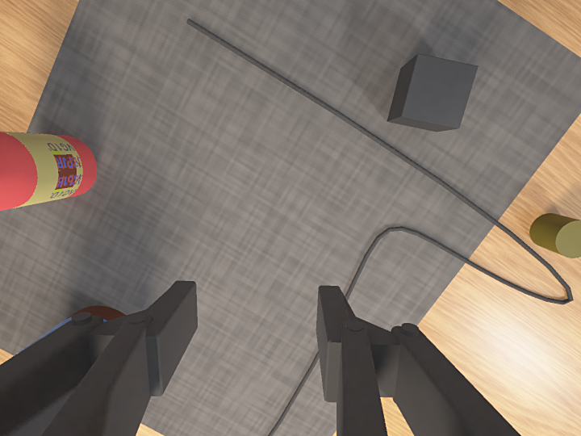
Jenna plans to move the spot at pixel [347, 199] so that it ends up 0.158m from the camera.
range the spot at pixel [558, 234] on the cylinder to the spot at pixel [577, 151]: 0.059m
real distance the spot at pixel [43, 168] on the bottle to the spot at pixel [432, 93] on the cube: 0.218m
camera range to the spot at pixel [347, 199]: 0.223m
